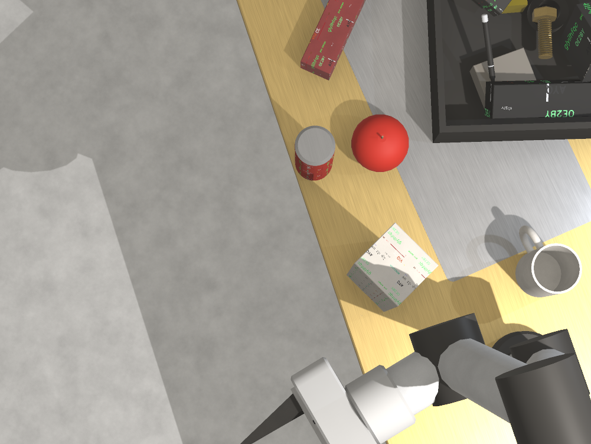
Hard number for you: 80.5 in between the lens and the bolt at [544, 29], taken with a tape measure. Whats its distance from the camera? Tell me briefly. 80.5 in.
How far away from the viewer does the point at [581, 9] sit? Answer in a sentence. It's 77.4 in away.
